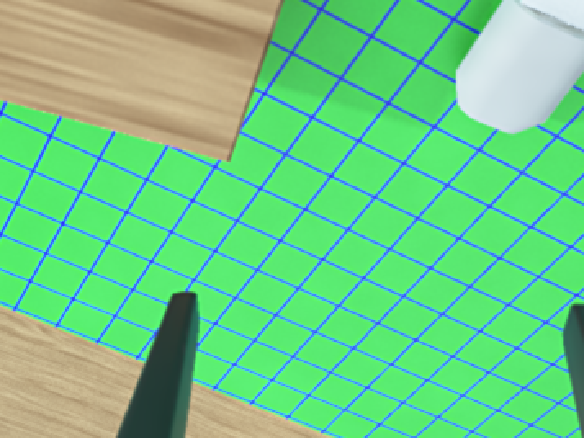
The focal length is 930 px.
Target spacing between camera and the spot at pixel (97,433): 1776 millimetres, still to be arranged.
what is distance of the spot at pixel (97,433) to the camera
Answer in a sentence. It's about 1616 millimetres away.
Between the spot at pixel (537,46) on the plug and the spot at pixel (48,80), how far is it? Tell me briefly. approx 103 millimetres
